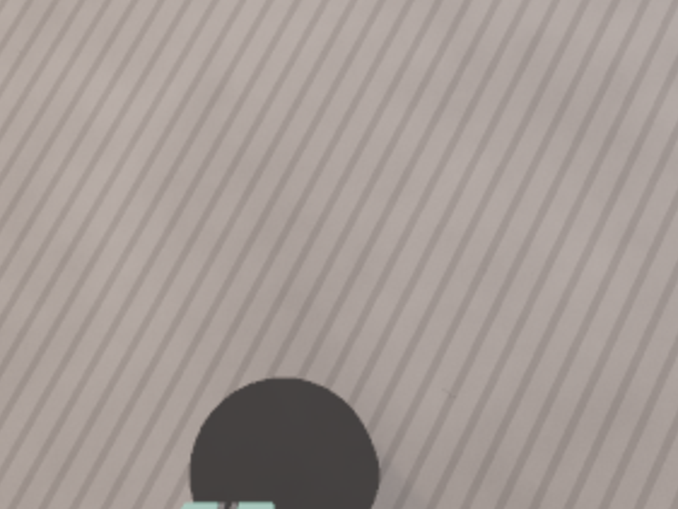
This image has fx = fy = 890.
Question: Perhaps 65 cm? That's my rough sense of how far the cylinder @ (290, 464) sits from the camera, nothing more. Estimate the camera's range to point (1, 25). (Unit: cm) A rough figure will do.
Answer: about 32 cm

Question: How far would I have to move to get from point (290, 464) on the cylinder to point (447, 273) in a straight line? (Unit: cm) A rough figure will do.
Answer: about 11 cm

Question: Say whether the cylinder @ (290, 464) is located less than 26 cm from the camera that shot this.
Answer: yes

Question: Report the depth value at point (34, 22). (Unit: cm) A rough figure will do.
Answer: about 32 cm

